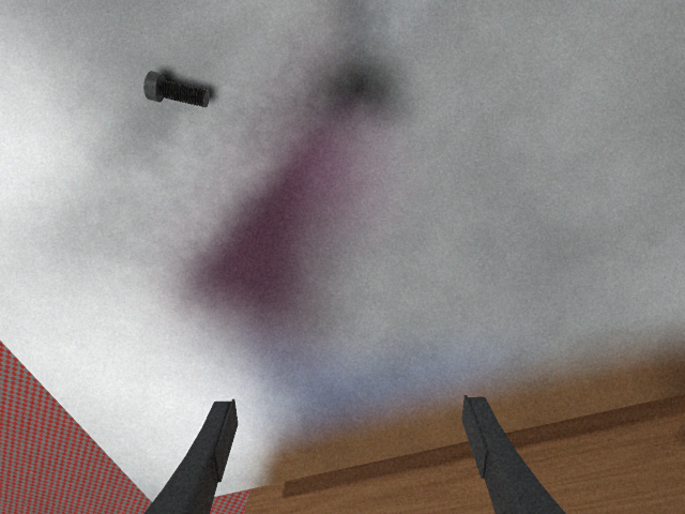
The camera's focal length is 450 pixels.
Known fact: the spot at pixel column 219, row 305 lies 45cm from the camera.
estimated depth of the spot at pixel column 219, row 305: 45cm
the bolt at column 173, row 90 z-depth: 34cm
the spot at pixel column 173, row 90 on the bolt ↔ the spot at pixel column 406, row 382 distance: 36cm
